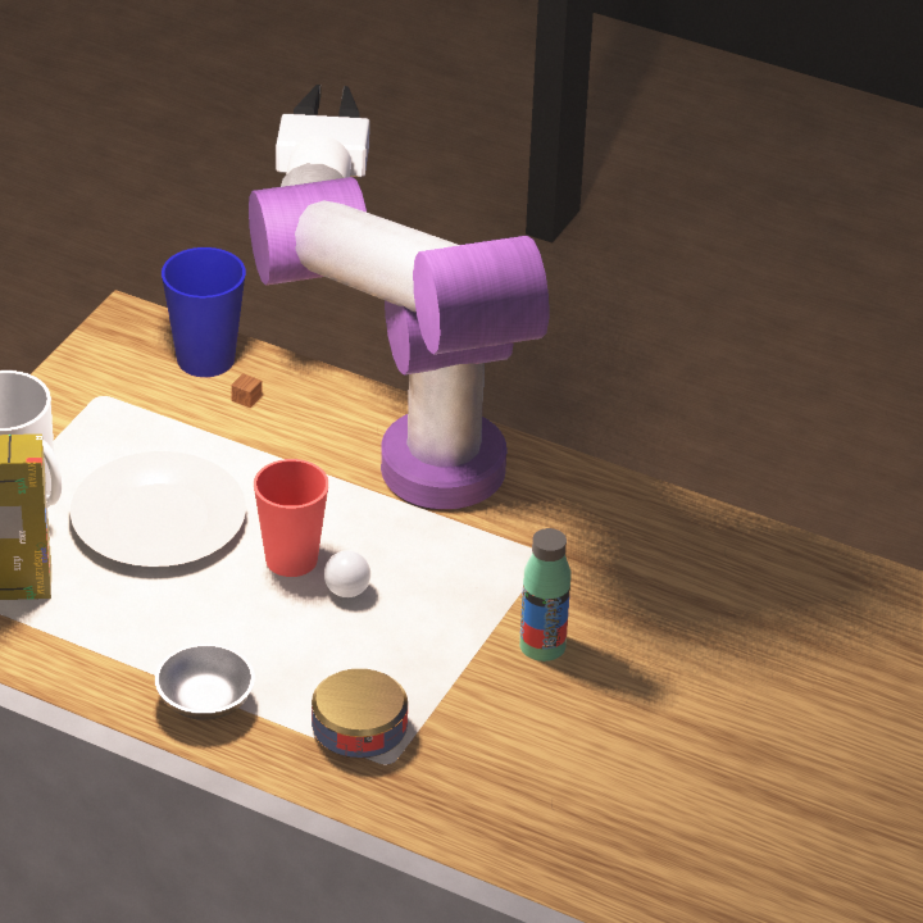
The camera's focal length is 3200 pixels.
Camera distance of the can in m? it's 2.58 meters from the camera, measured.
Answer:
2.58 meters.
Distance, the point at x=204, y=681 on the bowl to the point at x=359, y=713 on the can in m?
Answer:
0.15 meters.
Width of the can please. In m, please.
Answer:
0.08 meters.
